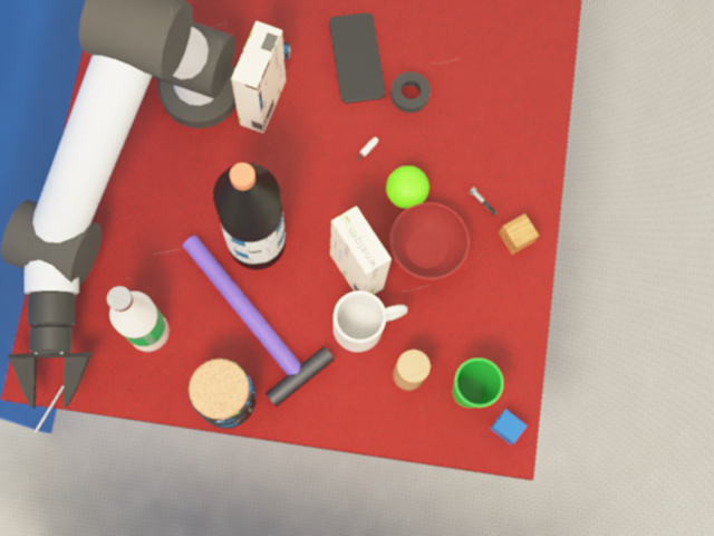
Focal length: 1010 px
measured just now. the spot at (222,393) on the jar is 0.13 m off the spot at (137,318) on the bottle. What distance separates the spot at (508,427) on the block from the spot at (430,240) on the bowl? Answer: 0.26 m
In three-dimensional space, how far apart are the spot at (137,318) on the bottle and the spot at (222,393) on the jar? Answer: 0.13 m
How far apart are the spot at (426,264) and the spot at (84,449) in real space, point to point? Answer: 0.81 m
